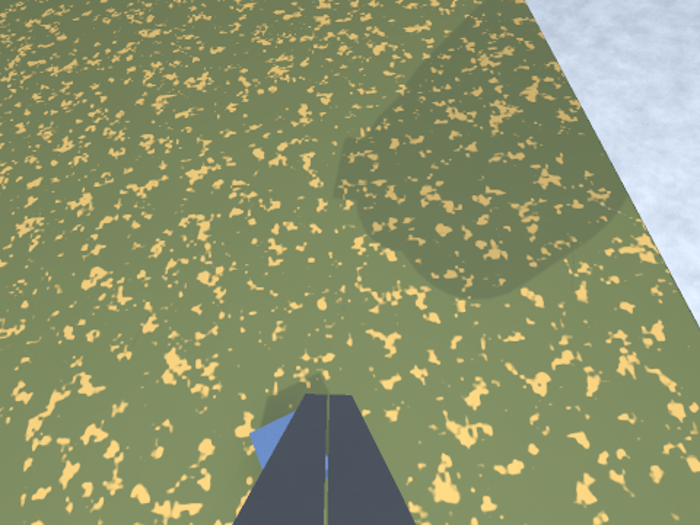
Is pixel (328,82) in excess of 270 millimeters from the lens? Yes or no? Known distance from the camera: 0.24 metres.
No.
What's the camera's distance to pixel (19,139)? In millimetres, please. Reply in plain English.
Pixel (19,139) has a depth from the camera of 233 millimeters.
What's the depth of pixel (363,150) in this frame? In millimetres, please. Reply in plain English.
The depth of pixel (363,150) is 215 millimeters.
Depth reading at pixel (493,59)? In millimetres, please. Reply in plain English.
Pixel (493,59) sits 241 millimeters from the camera.
